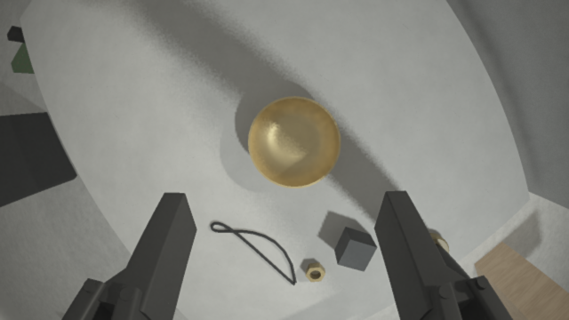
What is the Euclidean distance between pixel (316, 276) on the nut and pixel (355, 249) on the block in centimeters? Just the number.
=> 10.8
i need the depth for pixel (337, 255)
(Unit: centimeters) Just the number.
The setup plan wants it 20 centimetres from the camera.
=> 42.7
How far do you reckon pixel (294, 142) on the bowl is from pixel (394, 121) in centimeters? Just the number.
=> 16.8
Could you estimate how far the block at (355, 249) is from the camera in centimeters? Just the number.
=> 40.1
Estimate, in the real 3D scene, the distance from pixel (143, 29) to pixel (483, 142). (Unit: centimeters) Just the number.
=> 66.6
